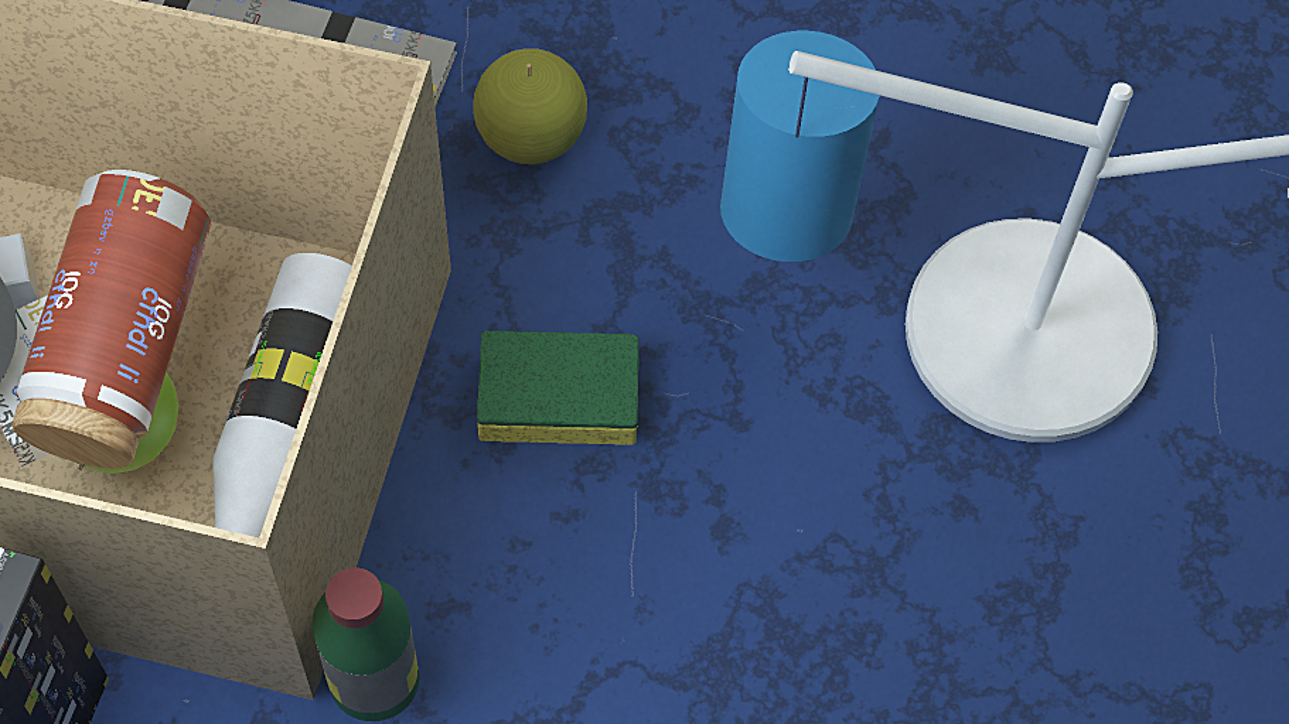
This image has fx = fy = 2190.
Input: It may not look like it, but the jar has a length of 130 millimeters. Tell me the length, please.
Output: 130 millimeters
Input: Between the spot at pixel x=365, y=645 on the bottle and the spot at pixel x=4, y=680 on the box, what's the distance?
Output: 153 millimeters
